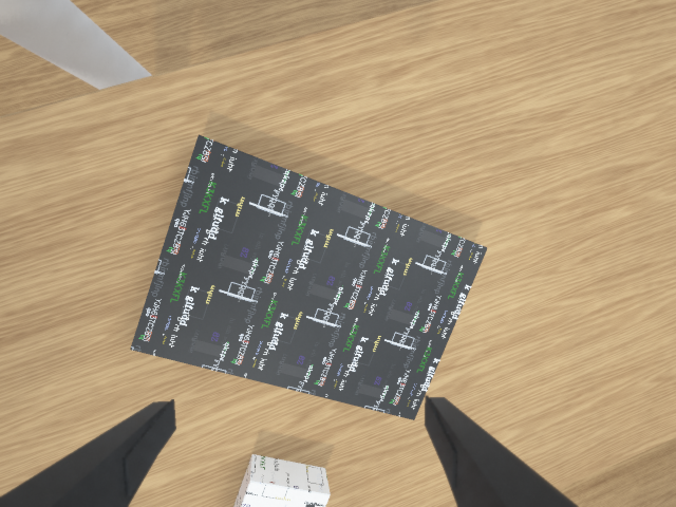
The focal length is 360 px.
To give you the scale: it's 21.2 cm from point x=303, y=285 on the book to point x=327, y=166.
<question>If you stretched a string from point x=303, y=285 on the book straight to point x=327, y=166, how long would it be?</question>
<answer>21.2 cm</answer>
